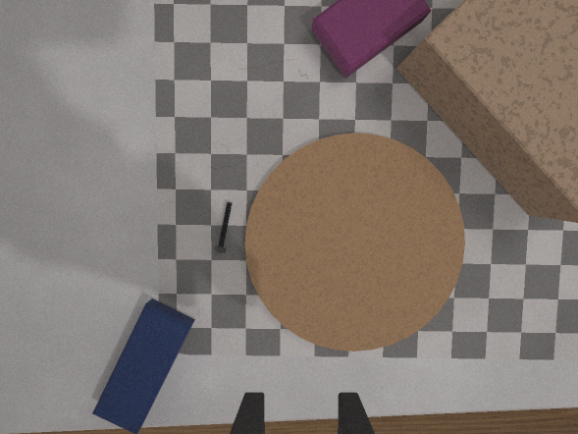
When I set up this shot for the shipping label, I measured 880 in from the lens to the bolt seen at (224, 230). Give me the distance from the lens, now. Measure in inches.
That 880 in doesn't fit this picture. I'd estimate 8.1 in.

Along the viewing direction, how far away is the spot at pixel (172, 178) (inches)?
8.1 in.

